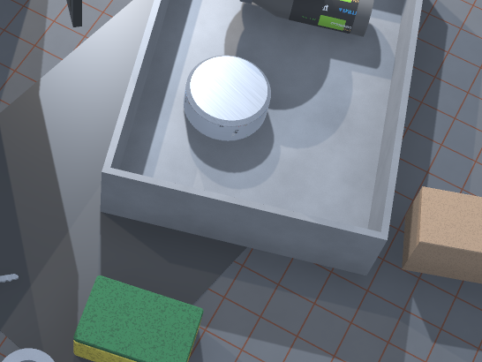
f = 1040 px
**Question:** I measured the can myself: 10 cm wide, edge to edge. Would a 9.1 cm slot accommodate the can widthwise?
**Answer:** No.

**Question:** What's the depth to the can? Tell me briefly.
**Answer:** The camera is 123 cm from the can.

